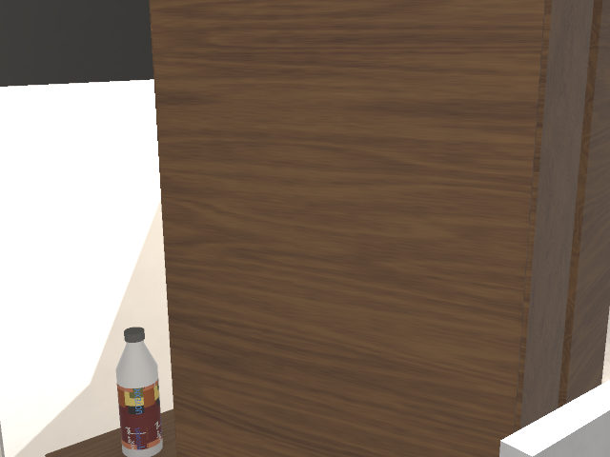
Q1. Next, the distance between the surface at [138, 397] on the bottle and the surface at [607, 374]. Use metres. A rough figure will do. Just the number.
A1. 2.37

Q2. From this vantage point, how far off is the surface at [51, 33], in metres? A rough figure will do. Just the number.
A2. 3.55

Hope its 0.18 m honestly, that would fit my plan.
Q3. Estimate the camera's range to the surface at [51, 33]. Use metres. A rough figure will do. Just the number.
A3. 3.55

